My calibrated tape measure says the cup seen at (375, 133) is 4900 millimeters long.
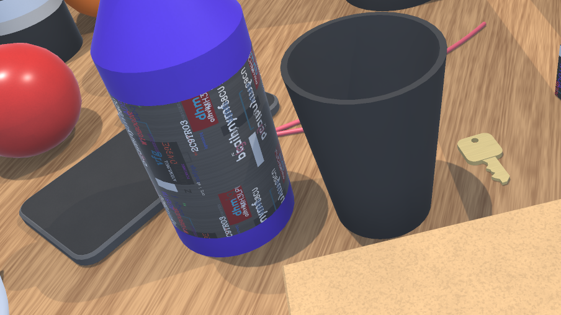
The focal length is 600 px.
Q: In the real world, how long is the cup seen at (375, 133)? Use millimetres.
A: Roughly 106 millimeters. The 4900 millimeters figure must have the wrong number or unit.
